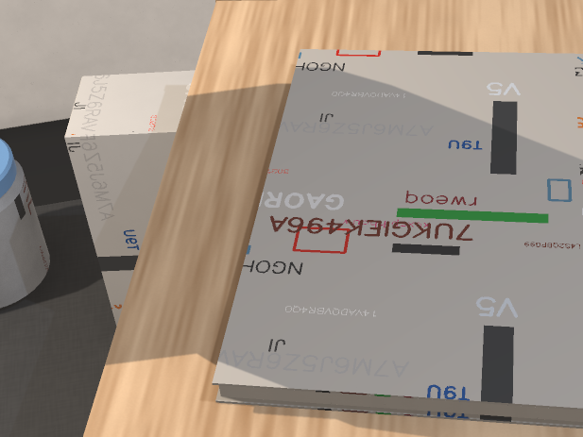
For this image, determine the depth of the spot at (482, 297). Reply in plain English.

Roughly 40.6 centimeters from the viewpoint.

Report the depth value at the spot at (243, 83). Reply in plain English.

The camera is 53.7 centimeters from the spot at (243, 83).

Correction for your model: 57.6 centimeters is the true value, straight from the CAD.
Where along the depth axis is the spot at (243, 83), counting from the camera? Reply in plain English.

The camera is 57.6 centimeters from the spot at (243, 83).

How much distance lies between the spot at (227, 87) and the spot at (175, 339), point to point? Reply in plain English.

Straight line: 17.1 centimeters.

